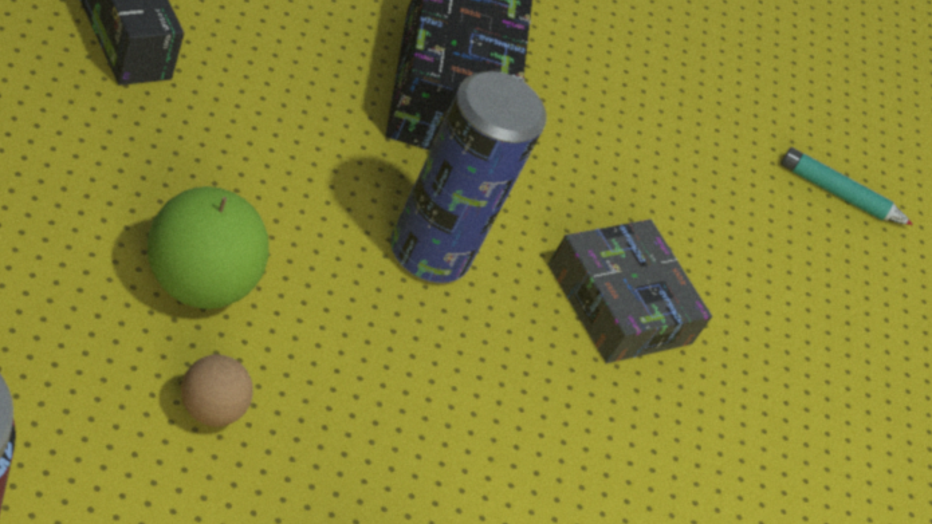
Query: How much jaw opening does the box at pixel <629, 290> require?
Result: About 7.4 centimeters.
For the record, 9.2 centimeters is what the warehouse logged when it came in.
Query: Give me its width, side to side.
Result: 9.2 centimeters wide.
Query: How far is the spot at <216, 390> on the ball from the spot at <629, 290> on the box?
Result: 35.9 centimeters
